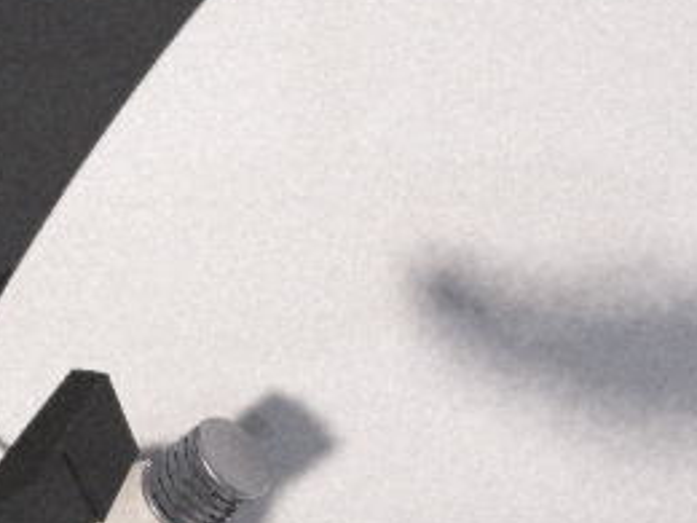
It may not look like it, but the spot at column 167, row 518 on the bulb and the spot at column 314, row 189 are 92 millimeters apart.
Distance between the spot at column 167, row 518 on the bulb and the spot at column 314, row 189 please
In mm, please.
92 millimeters.
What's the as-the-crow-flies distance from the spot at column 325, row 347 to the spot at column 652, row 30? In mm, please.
115 millimeters.
